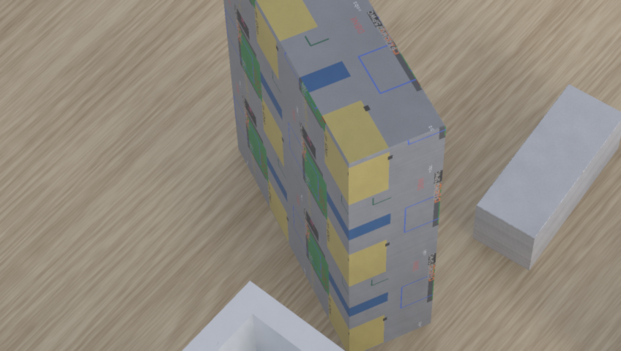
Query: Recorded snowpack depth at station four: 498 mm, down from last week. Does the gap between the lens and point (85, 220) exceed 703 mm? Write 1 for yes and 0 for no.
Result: 1
